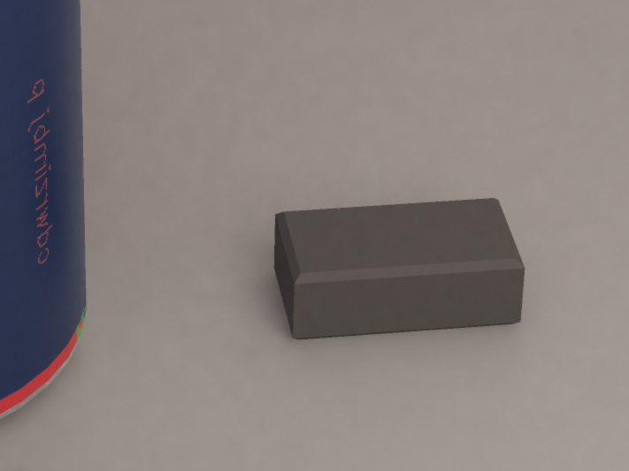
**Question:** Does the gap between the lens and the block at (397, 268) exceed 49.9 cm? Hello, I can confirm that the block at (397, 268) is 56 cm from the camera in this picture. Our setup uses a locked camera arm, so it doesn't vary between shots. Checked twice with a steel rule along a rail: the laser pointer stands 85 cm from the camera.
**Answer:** Yes

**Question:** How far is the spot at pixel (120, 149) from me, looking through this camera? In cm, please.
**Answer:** 62.1 cm

